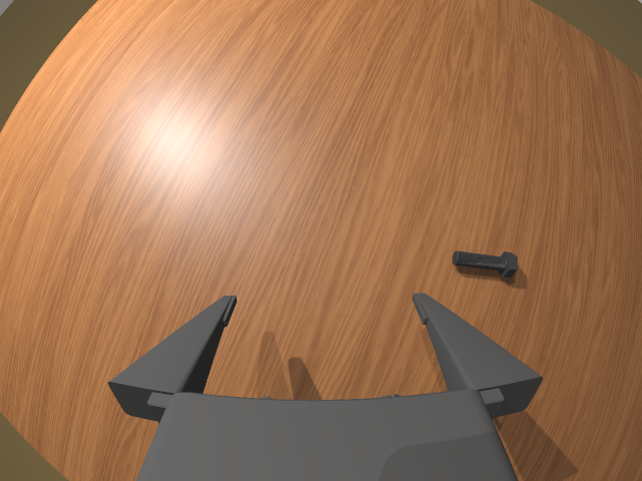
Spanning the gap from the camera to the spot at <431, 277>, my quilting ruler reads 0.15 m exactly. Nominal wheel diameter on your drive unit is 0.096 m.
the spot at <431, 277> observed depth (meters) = 0.15
